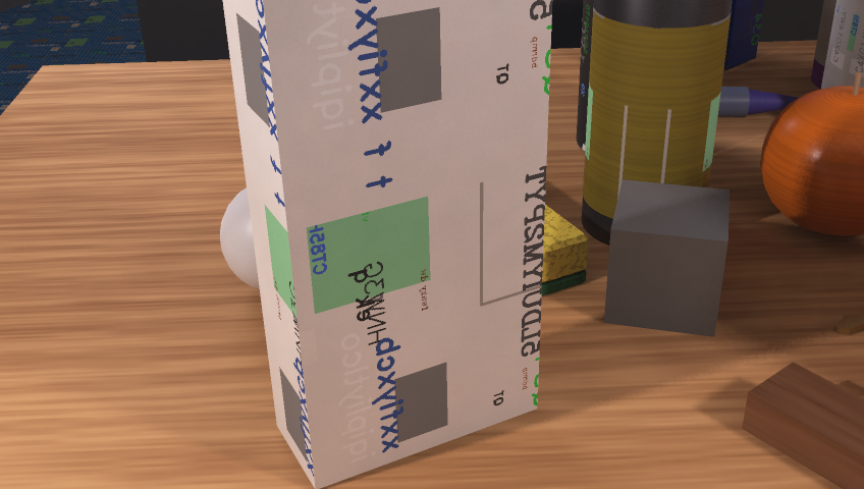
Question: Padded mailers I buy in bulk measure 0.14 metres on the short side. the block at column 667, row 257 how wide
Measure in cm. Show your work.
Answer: Depth ≈ 40.8 cm
Edges: (609, 249), (724, 263)
Apparent size = √((724 - 609)² + (263 - 249)²) = 116 px
Focal length ≈ 1020 px
Actual size = depth × apparent size / focal length = 40.8 × 116 / 1020 = 4.6 cm
